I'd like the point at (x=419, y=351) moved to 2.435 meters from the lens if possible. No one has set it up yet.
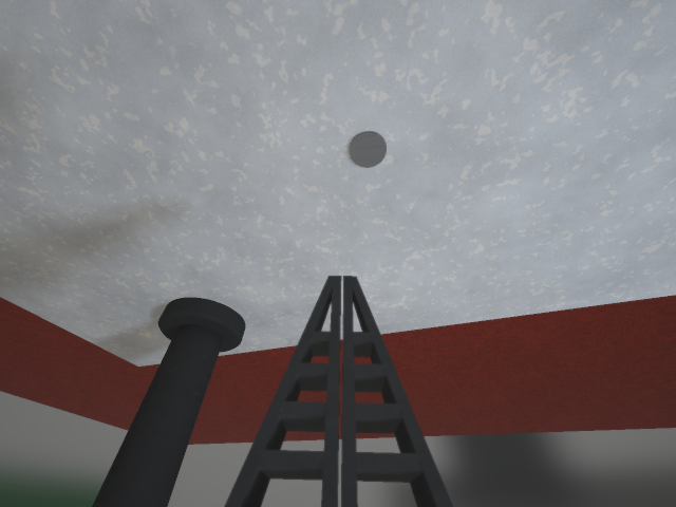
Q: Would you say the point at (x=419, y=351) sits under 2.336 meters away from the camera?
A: yes
